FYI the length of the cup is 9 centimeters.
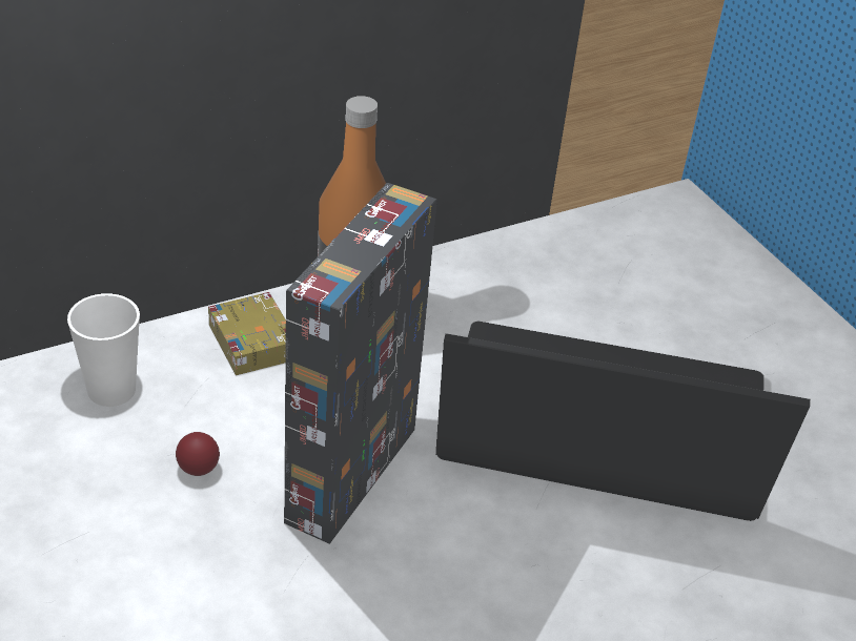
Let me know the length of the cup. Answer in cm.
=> 9 centimeters.
